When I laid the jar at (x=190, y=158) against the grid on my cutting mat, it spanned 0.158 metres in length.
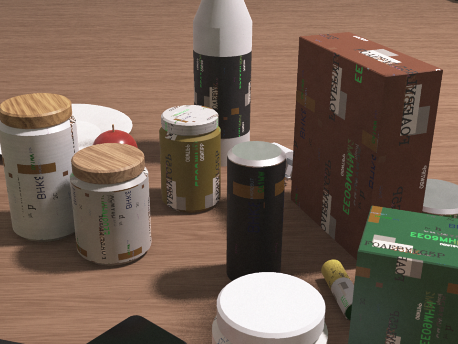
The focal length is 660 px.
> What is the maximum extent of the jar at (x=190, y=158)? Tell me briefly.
It's 0.158 metres.
